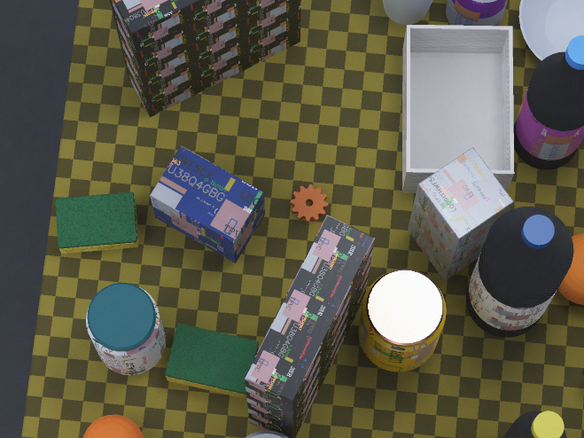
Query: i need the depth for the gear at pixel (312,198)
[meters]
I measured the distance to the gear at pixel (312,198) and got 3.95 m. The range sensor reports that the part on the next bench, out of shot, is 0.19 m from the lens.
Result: 3.95 m
